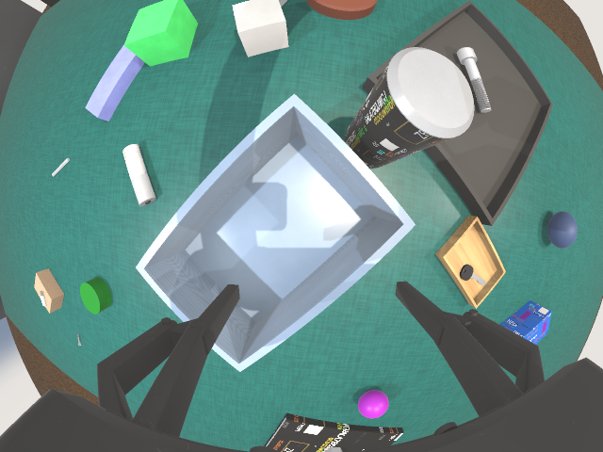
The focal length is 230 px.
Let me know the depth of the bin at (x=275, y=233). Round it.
9 in

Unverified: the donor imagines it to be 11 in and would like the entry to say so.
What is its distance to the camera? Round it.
9 in

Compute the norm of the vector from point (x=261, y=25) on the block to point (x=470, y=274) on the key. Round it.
14 in

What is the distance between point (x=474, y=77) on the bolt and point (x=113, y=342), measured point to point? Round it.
25 in

